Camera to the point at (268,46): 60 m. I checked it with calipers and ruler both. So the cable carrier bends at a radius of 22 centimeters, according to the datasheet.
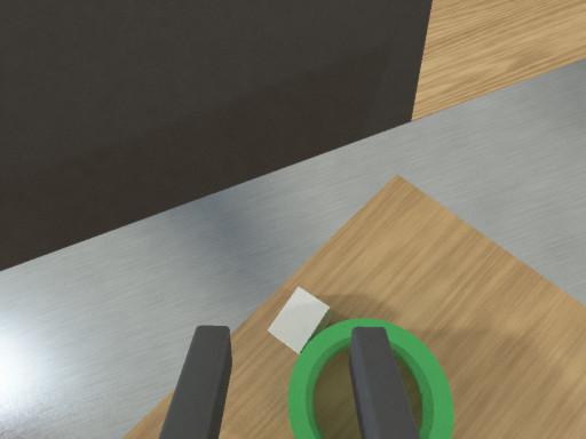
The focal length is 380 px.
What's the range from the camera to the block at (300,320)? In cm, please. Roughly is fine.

27 centimeters

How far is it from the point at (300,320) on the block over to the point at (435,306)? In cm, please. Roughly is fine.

11 centimeters

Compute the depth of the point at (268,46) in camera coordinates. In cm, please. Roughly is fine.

About 60 centimeters, going by the photo. Is 60 m a typo?

